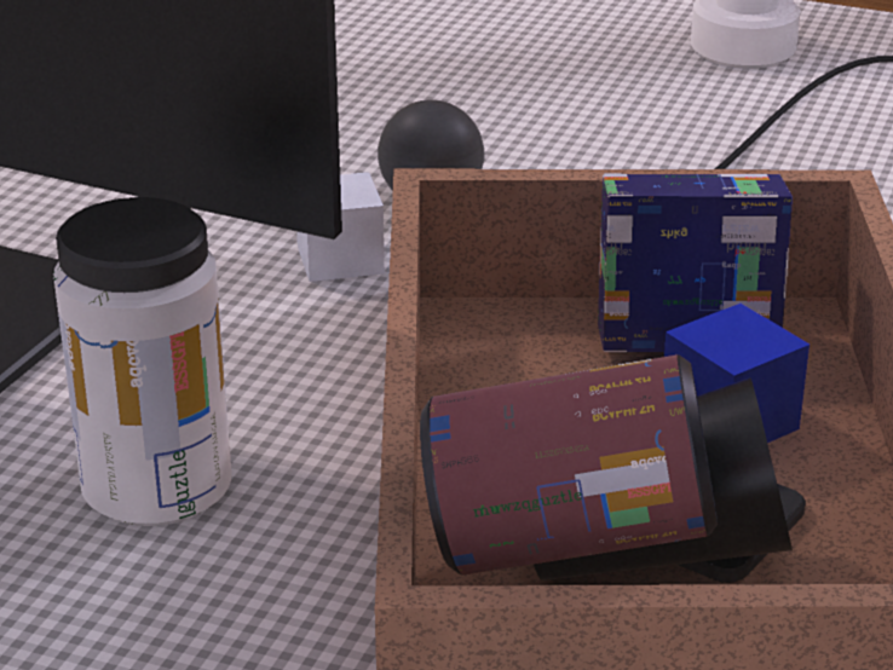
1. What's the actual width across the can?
~2.8 inches
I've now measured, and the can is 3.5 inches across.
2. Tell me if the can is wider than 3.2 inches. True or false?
True
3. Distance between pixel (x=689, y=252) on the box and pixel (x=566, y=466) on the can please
~13.6 inches
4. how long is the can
~5.3 inches
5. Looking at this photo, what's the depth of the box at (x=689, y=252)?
~48.9 inches
